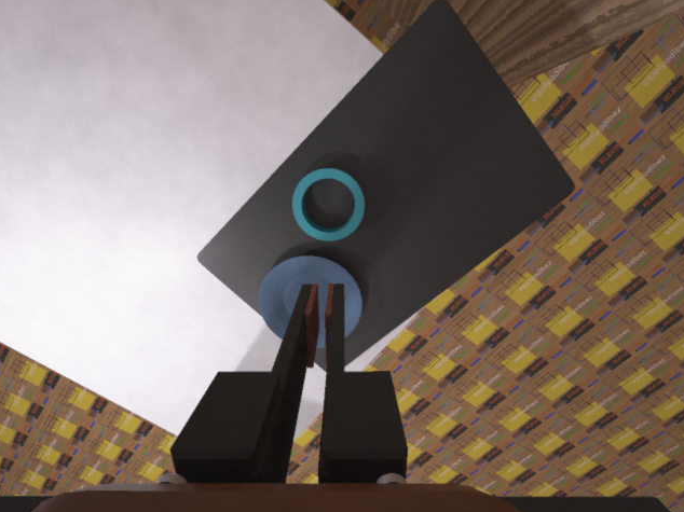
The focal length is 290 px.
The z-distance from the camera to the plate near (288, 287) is 47 cm.
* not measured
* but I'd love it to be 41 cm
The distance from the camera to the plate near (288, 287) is 47 cm.
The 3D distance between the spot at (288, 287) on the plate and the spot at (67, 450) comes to 223 cm.
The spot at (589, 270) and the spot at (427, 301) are 121 cm apart.
